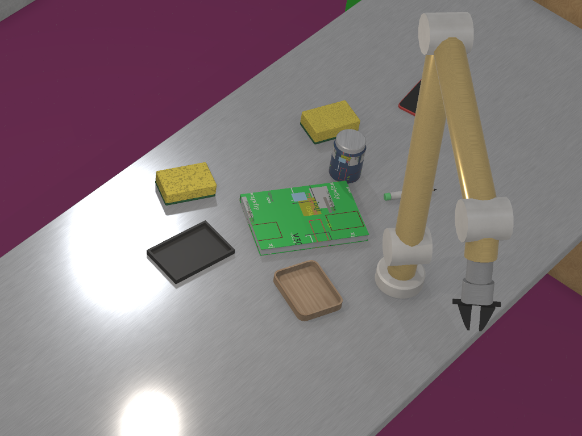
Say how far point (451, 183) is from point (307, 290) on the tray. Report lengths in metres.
~0.47 m

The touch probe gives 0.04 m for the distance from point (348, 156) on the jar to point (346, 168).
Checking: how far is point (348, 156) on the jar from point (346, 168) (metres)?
0.04 m

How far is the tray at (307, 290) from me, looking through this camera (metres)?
~4.14 m

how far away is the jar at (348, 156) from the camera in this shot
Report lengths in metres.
~4.32 m

